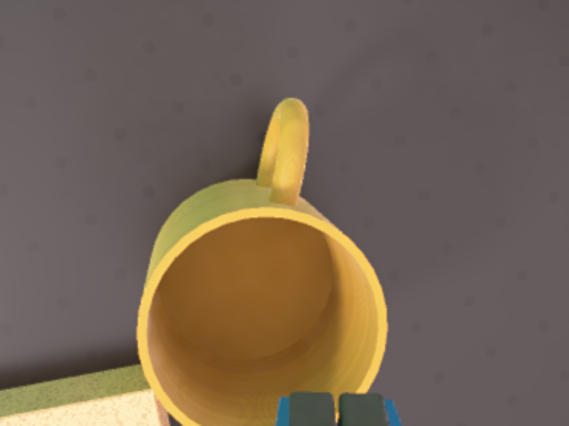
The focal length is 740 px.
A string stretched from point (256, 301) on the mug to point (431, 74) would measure 12.6 centimeters.
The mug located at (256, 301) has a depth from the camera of 32.7 centimeters.
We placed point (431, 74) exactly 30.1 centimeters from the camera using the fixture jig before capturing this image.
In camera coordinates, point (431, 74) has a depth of 30.1 centimeters.
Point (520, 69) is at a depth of 30.6 centimeters.
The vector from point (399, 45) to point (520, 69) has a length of 5.2 centimeters.
